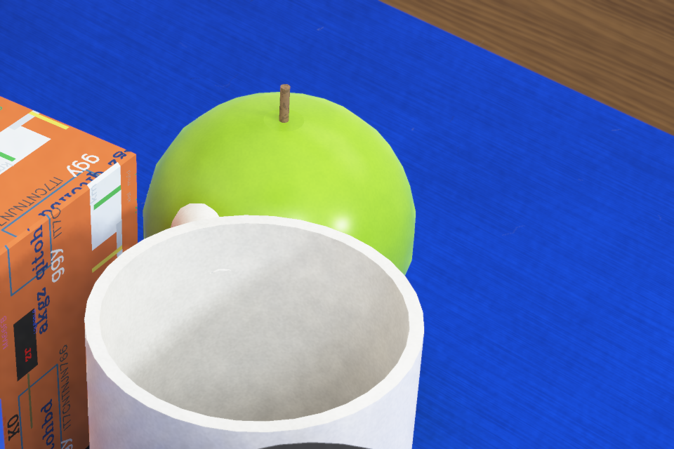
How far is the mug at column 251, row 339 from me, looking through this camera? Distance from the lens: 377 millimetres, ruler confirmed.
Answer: 377 millimetres
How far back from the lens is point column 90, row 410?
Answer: 337 millimetres
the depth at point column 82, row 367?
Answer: 400 millimetres
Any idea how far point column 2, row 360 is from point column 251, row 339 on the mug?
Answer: 51 millimetres
